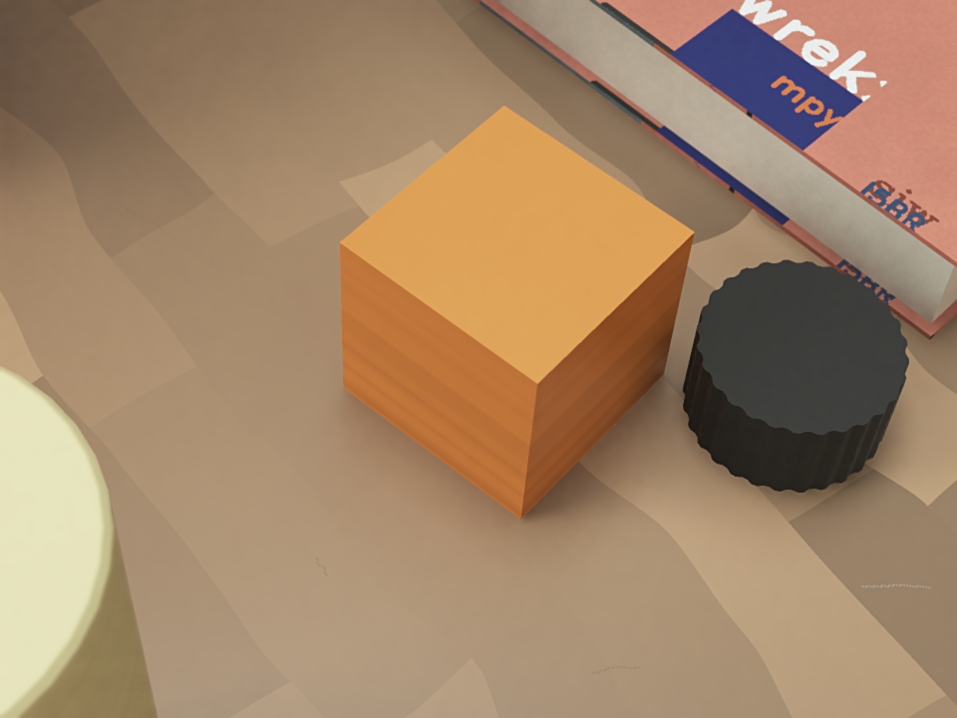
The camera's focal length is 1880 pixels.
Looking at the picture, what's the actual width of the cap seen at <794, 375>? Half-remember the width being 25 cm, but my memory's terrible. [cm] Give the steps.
Depth ≈ 26.6 cm
Opposite edges: (691, 351), (897, 402)
Span in pixels = sqrt((897 - 691)^2 + (402 - 351)^2) = 212 px
True span = depth * span in pixels / focal length = 26.6 * 212 / 1880 = 3.0 cm
